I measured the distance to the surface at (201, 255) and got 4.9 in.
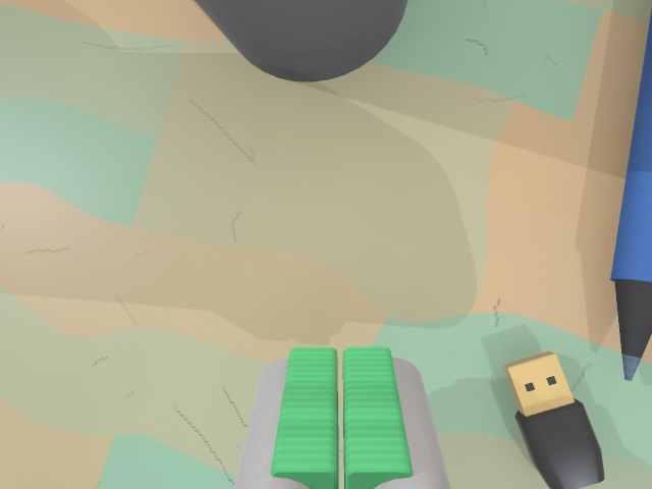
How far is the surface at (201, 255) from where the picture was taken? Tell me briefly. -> The scene depth at the surface at (201, 255) is 4.9 in.
